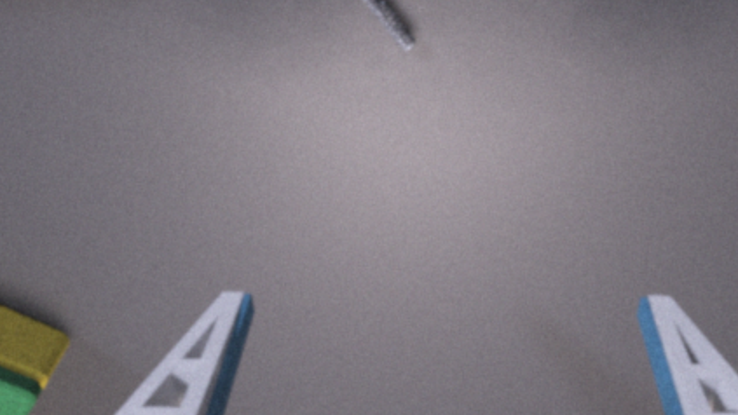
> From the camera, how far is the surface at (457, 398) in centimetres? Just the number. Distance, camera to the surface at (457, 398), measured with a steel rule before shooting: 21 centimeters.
21
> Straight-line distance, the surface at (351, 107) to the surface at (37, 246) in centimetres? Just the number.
9
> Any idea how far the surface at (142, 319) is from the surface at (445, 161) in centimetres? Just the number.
9
